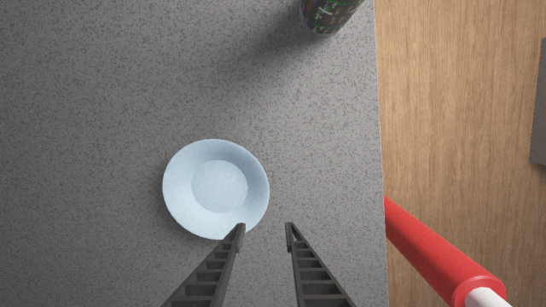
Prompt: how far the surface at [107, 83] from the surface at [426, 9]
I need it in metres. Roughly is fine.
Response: 1.3

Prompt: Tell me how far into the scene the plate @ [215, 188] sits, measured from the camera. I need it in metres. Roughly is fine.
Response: 0.3

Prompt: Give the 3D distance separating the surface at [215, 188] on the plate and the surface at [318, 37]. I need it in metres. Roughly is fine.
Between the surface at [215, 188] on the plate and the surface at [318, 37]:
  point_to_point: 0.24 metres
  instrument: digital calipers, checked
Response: 0.24

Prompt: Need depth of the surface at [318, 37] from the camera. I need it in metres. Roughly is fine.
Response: 0.24

